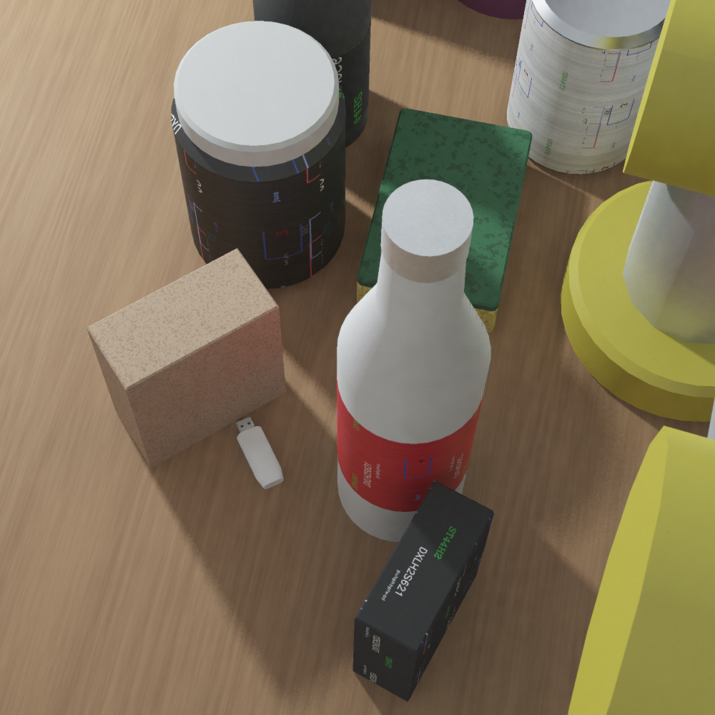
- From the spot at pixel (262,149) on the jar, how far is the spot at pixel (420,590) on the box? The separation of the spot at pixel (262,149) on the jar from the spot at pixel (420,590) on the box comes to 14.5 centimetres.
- 14.5 centimetres
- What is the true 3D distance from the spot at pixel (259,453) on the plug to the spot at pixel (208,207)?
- 8.6 centimetres
